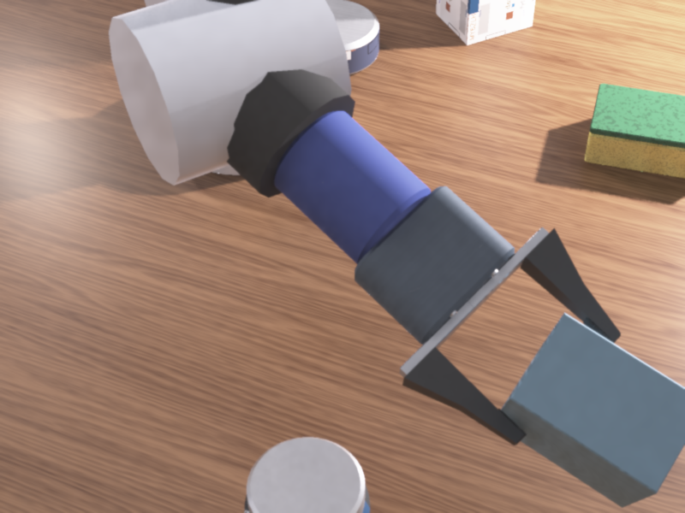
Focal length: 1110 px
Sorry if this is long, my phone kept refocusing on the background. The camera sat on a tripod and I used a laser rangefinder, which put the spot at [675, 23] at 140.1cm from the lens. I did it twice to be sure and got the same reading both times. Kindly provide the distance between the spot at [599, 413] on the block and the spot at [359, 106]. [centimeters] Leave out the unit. 62.9
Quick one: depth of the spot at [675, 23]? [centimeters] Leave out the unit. 140.1
